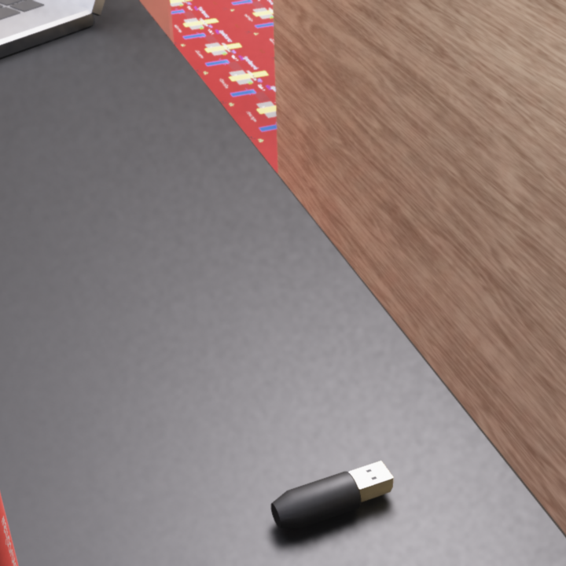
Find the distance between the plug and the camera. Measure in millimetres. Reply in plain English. The camera is 310 millimeters from the plug.
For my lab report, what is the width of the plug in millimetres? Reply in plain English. Just about 12 millimeters.
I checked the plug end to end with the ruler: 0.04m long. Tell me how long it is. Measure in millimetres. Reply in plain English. According to the information above, 40 millimeters.
